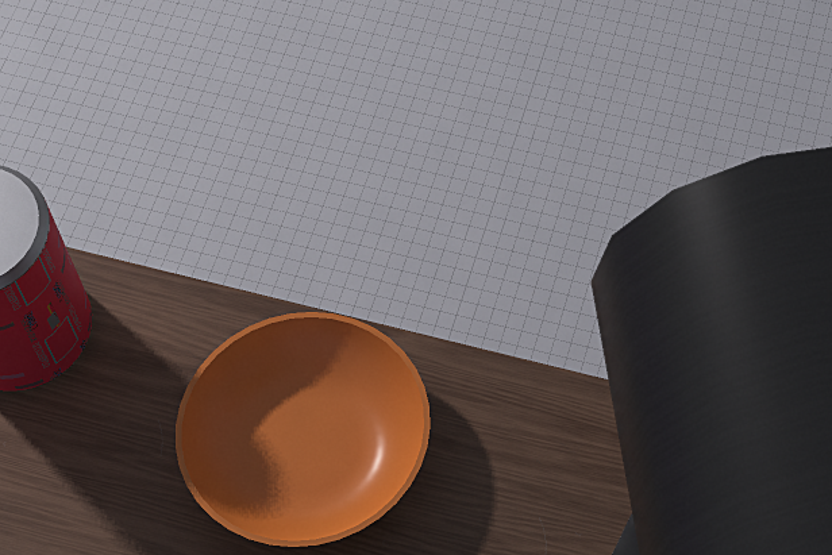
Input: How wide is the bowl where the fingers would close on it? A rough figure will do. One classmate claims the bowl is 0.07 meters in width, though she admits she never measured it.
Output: around 0.12 meters
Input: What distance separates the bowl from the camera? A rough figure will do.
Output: around 1 meter
